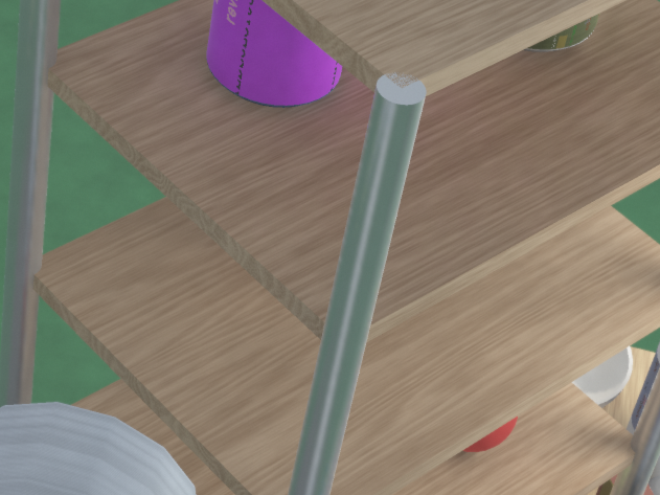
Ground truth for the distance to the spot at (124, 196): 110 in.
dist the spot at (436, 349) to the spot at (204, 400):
5.7 in.
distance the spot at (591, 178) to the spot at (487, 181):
2.3 in.
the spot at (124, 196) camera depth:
110 in.
